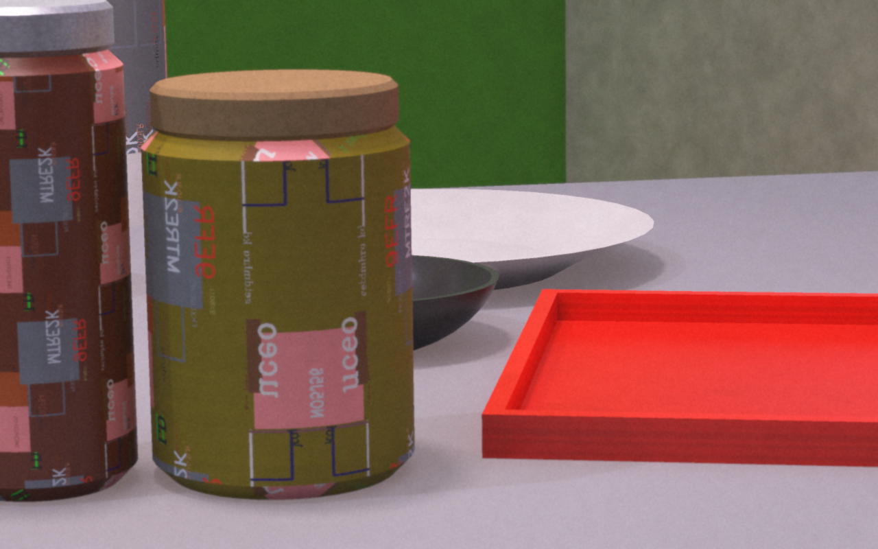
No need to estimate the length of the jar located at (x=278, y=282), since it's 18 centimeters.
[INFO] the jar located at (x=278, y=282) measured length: 18 centimeters
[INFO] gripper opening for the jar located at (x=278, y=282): 11 centimeters
